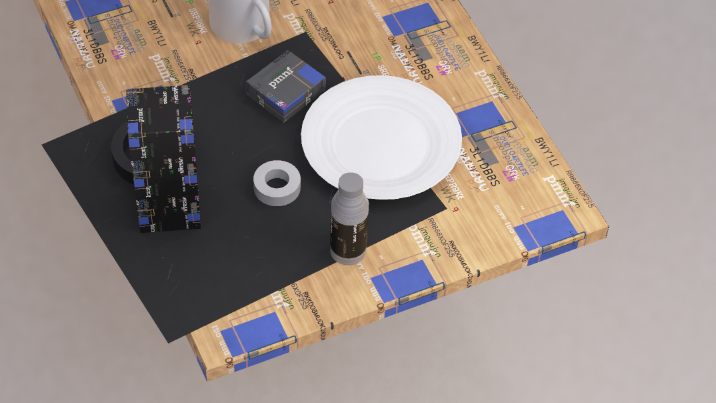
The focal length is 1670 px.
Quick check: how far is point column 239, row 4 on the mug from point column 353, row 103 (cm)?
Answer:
21 centimeters
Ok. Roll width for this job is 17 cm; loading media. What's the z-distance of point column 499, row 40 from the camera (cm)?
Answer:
320 centimeters
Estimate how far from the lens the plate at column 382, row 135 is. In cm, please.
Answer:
223 centimeters
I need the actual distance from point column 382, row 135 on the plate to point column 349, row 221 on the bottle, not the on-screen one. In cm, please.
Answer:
23 centimeters
